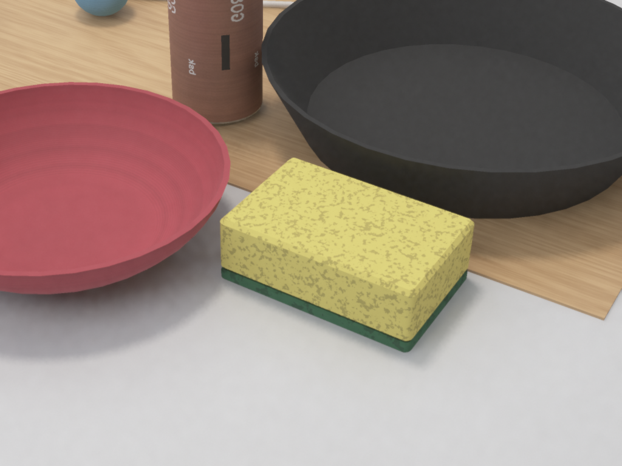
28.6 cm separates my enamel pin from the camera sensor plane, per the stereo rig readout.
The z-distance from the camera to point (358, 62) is 70.7 cm.
